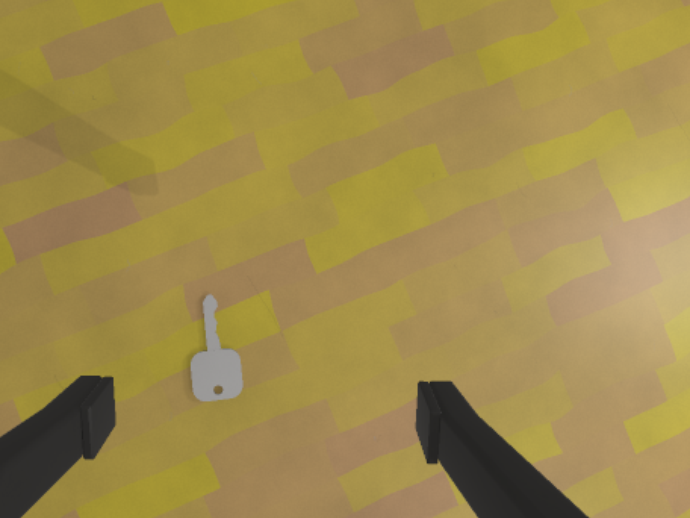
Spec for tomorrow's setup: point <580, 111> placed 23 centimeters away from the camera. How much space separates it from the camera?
Around 30.7 centimeters.
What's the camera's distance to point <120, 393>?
It's 25.8 centimeters away.
